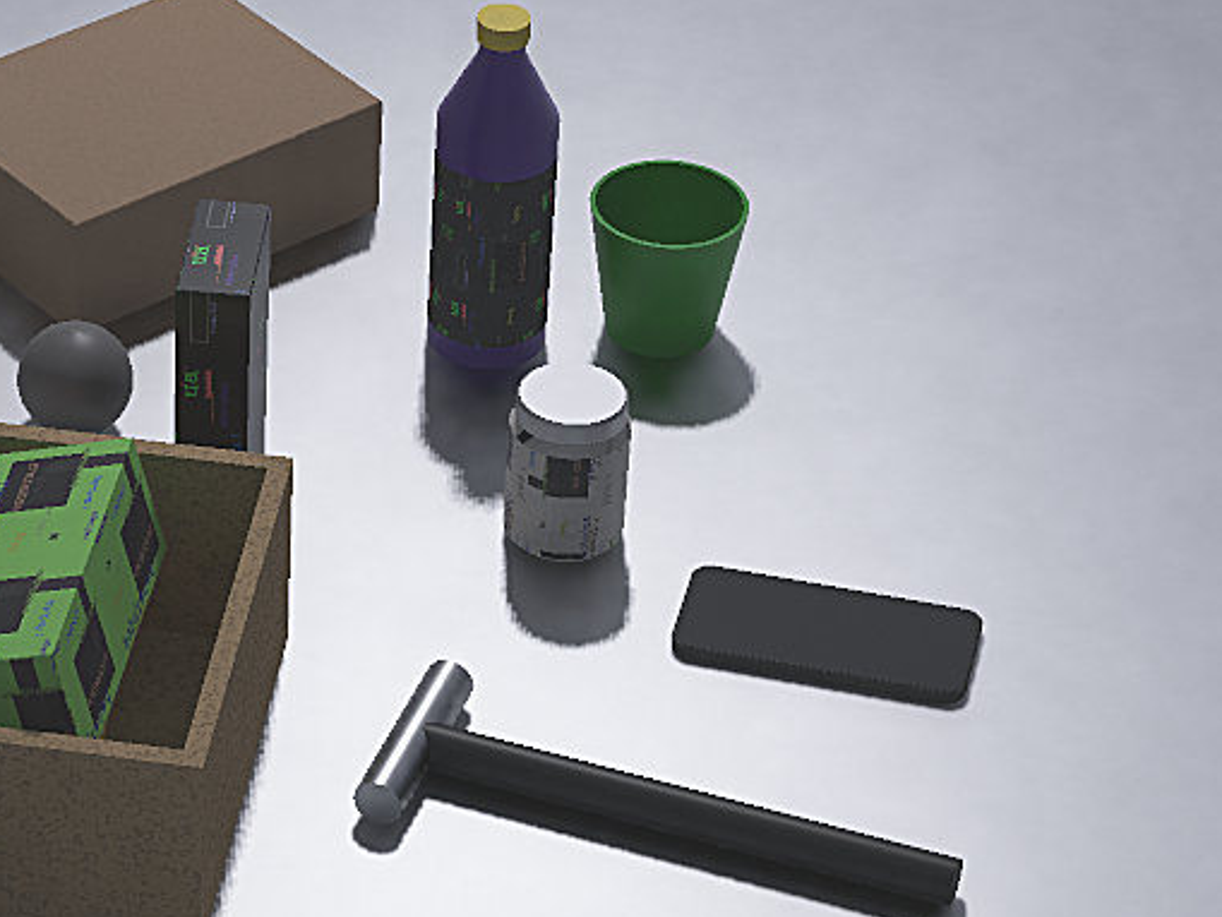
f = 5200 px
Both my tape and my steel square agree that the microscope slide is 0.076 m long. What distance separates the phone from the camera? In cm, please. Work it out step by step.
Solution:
Actual size ≈ 16.0 cm
Endpoints: (681, 607), (974, 659)
Apparent size = √((974 − 681)² + (659 − 607)²) = 298 px
Depth = focal length × actual size ÷ apparent size = 5200 × 16.0 ÷ 298 = 279.2 cm
